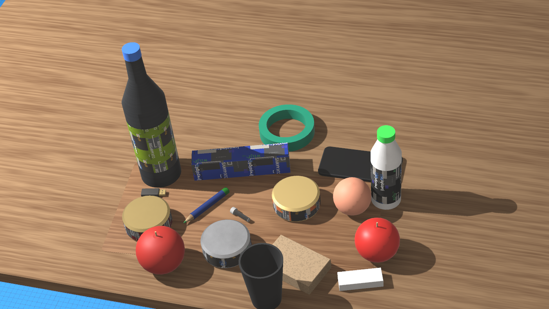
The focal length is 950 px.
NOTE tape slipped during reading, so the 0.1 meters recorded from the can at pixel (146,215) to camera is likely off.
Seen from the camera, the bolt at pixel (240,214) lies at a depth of 1.7 meters.
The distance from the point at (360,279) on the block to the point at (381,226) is 0.1 meters.
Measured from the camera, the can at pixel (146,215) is 1.7 meters away.
